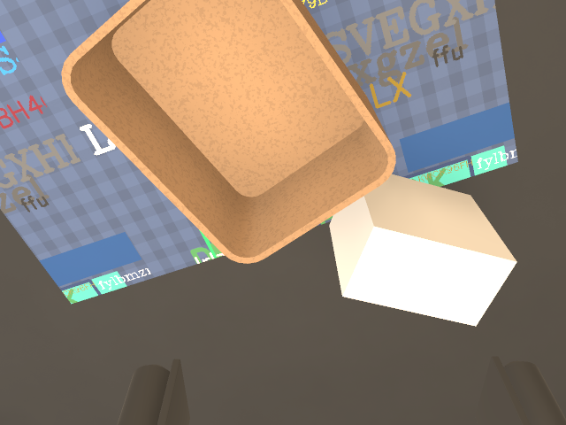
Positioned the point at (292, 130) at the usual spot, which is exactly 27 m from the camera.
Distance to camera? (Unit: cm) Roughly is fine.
About 27cm, going by the photo. Is 27 m a typo?

